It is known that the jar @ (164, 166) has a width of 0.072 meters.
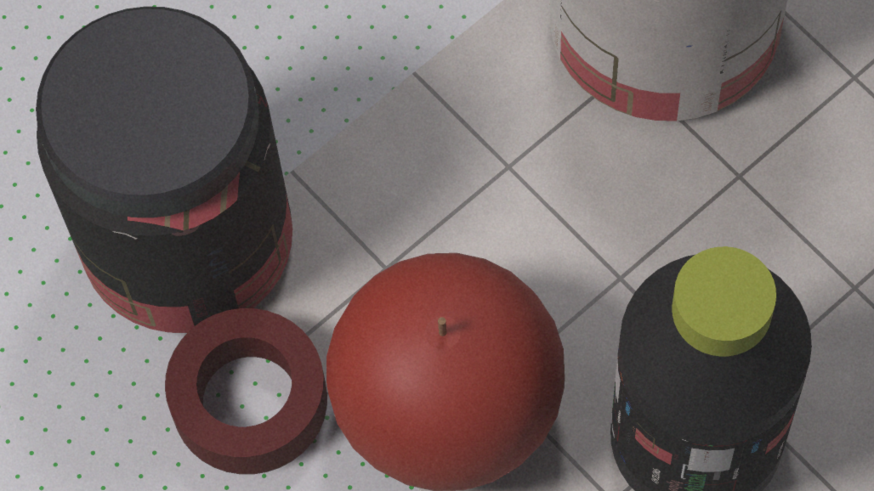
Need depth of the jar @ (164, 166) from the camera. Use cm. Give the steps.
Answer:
Physical span = 7.2 cm (from the question)
Opposite edges: (59, 206), (272, 126)
Apparent span = sqrt((272 - 59)**2 + (206 - 126)**2) = 228 px
Focal length ~ 2560 px
Distance = focal length * physical span / apparent span = 2560 * 7.2 / 228 = 80.8 cm
